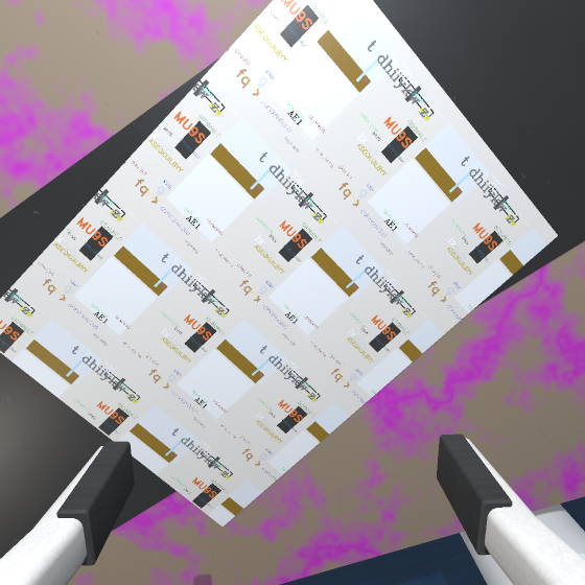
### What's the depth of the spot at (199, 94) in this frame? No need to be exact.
23 centimetres.

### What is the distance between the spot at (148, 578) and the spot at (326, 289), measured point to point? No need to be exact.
25 centimetres.

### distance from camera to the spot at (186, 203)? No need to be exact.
25 centimetres.

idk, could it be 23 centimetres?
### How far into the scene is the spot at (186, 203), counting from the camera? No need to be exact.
25 centimetres.

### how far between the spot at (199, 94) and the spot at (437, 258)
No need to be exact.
17 centimetres.

